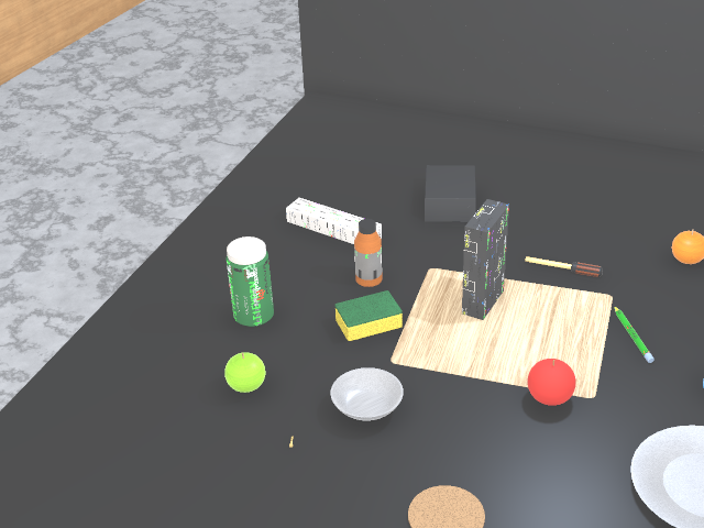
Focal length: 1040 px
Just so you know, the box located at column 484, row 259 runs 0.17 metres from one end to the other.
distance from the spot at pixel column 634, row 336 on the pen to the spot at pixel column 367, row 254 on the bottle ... 0.39 metres
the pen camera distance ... 1.44 metres
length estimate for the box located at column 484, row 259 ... 0.17 metres
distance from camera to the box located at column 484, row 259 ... 1.42 metres
